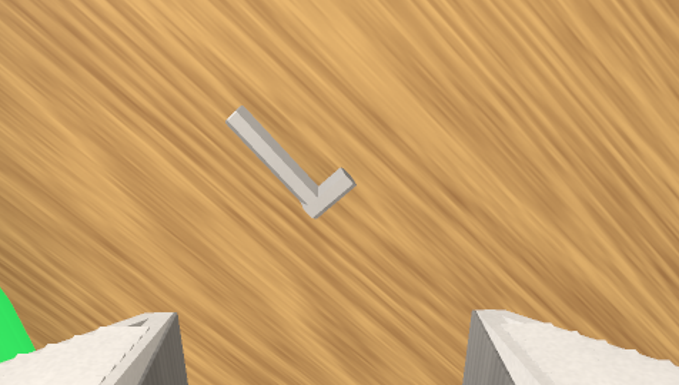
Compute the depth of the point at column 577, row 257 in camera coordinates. 155 mm
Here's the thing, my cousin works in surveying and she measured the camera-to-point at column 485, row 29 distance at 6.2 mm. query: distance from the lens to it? Roughly 135 mm. The 6.2 mm figure must have the wrong number or unit.
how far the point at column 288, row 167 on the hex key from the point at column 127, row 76 51 mm
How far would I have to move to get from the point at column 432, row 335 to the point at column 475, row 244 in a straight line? 35 mm
